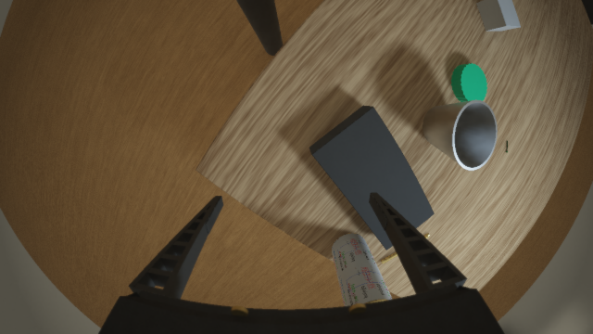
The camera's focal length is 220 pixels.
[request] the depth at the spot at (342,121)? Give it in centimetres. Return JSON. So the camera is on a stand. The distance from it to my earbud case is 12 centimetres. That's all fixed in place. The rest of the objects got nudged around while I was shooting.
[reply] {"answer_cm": 26.1}
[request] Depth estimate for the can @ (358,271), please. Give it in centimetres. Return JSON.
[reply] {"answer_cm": 22.7}
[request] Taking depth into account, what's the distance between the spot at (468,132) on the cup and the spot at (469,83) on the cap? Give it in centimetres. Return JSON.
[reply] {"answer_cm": 6.9}
